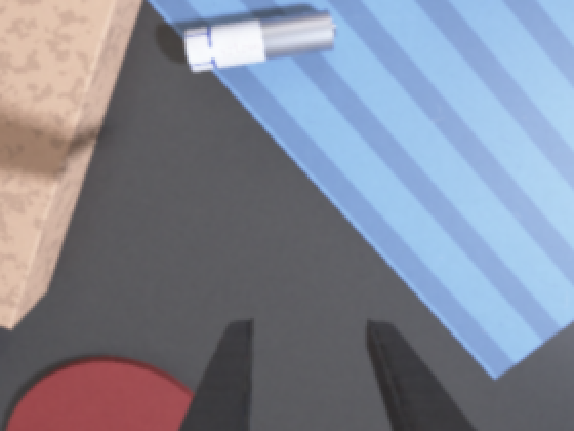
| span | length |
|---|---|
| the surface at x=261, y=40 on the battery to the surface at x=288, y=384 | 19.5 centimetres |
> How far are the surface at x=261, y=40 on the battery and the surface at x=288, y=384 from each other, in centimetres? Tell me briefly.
Straight line: 19.5 centimetres.
